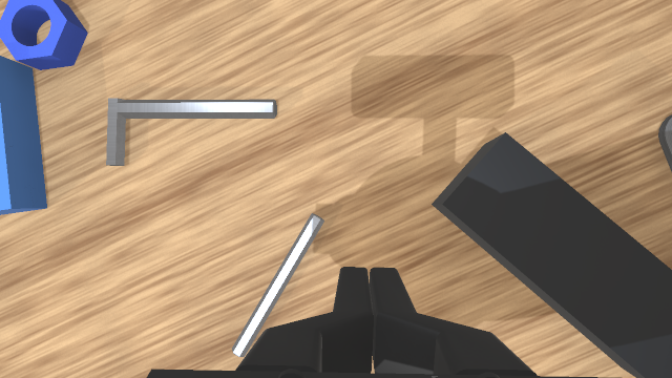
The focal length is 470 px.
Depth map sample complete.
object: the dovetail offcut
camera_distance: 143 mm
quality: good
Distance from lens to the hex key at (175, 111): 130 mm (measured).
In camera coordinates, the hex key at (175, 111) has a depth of 130 mm.
